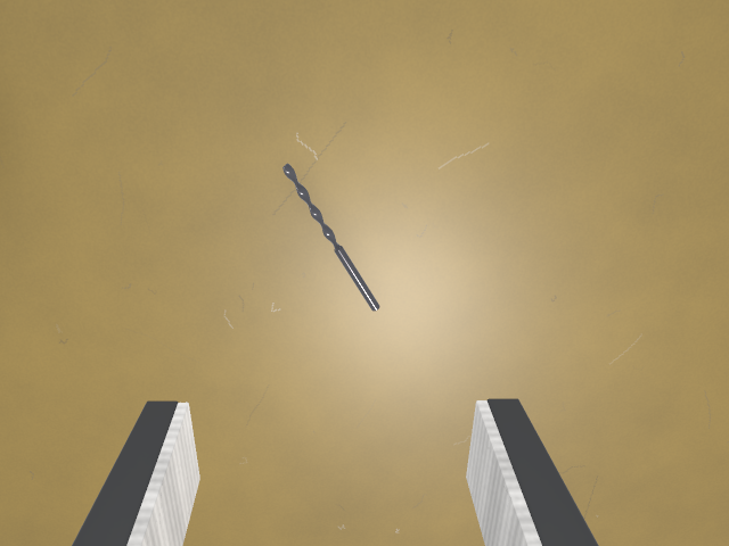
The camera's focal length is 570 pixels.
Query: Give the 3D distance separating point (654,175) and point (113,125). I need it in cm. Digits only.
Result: 16.3
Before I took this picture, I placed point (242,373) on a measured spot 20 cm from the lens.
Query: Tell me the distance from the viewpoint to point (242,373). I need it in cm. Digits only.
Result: 20
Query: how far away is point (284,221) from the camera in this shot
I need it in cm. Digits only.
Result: 18.1
